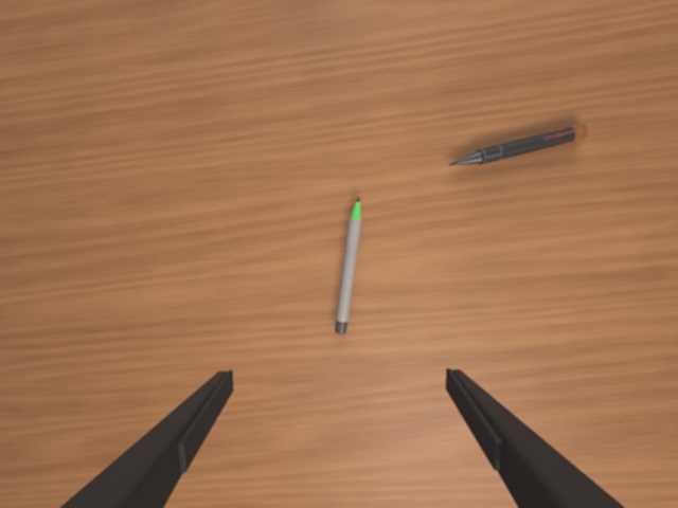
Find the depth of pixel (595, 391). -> 0.235 meters
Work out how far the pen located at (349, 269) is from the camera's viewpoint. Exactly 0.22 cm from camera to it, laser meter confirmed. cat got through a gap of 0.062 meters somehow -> About 0.218 meters, going by the photo. Is 0.22 cm a typo?
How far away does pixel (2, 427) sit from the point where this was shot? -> 0.266 meters
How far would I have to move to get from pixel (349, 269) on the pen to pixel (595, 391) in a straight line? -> 0.215 meters
